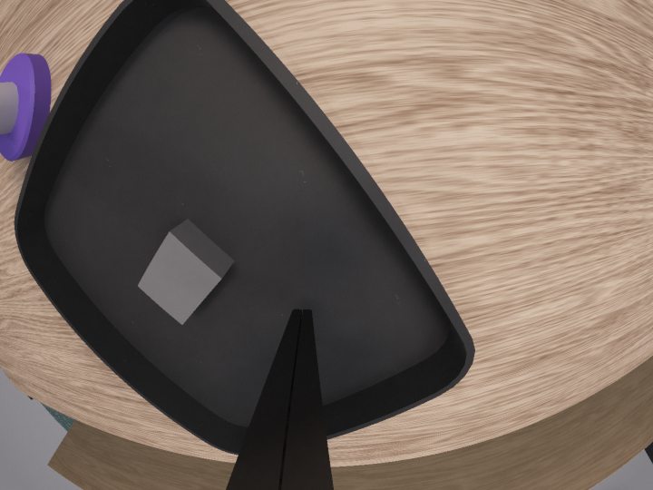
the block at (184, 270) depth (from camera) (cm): 13.8
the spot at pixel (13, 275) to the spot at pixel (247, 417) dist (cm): 32.9
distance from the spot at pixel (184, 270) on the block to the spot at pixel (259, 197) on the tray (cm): 5.7
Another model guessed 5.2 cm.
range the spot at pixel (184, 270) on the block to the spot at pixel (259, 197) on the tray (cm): 5.7
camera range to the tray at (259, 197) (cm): 14.3
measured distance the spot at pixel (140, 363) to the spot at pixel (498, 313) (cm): 28.9
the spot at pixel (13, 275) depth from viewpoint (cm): 18.5
